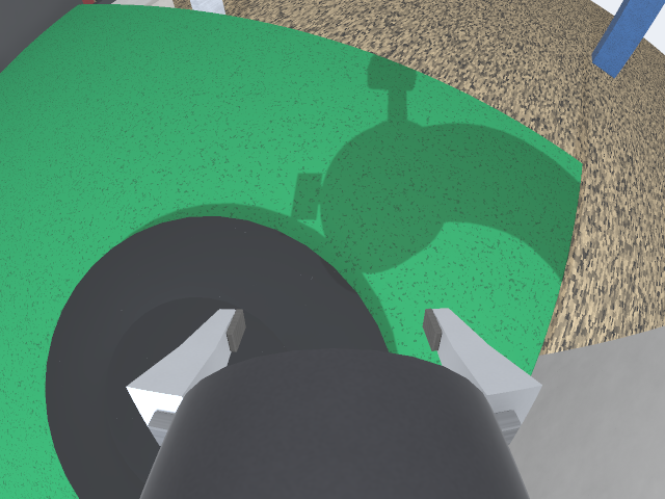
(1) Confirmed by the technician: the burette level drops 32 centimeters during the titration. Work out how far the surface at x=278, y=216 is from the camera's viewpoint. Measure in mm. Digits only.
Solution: 222
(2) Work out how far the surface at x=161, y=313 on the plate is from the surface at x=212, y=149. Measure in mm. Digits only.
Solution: 135
